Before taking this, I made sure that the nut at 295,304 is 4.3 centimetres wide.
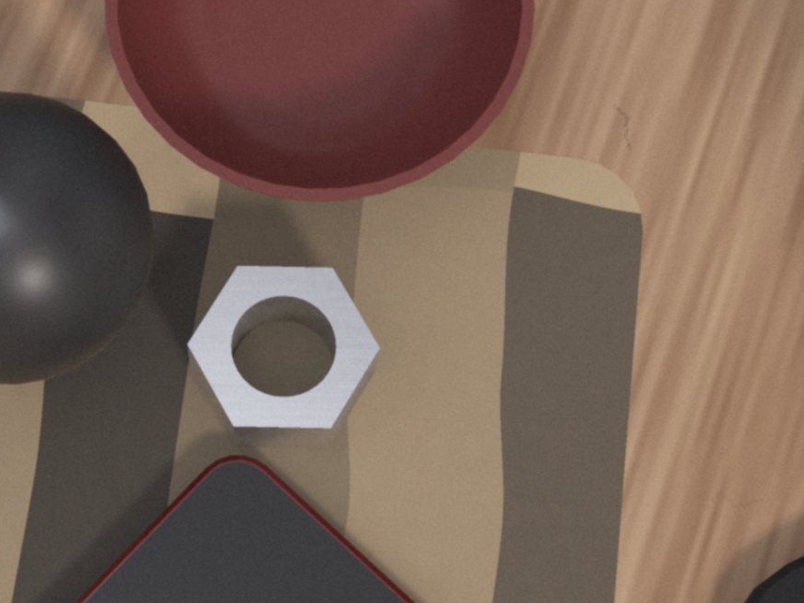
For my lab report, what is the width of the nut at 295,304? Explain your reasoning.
Real size ~ 4.3 cm (given)
There's nothing to calculate: the width is 4.3 cm.
